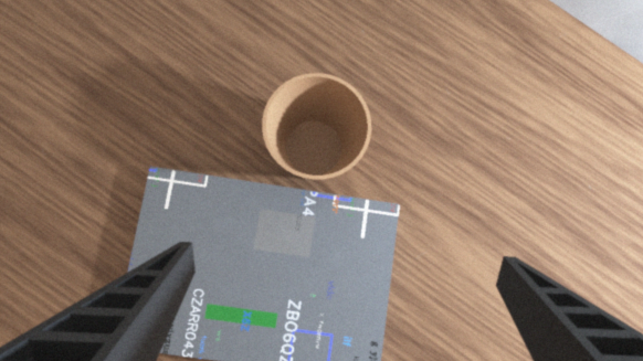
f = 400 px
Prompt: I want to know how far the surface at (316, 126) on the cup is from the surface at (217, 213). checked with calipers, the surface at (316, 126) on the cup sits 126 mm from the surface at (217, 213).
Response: 126 mm

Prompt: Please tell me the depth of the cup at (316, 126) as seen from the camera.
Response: 394 mm

